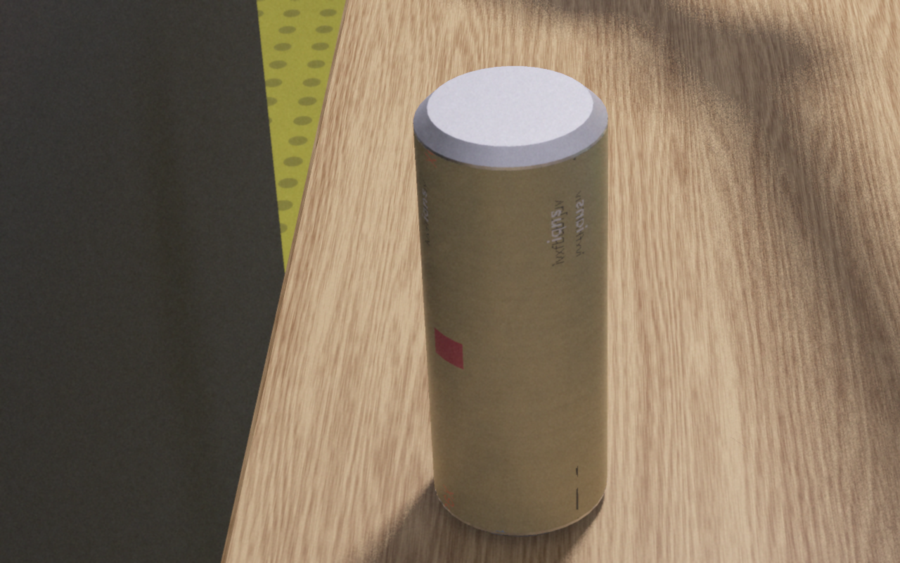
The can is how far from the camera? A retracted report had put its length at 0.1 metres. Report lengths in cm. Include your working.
Physical size ~ 13.9 cm
Opposite edges: (510, 66), (510, 535)
Apparent size = 535 - 66 = 469 px
Focal length ~ 2020 px
Distance from the camera = focal length * physical size / apparent size = 2020 * 13.9 / 469 = 59.9 cm
